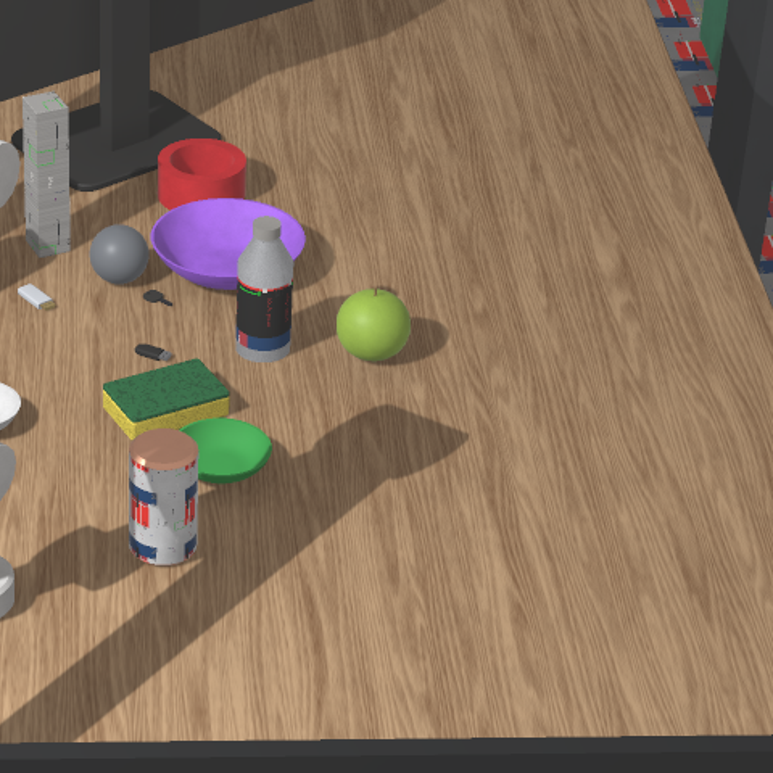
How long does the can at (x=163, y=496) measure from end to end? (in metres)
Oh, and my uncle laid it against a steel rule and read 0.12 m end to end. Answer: 0.12 m
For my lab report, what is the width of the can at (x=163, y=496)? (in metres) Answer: about 0.06 m
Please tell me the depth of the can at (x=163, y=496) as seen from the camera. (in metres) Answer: about 2.27 m
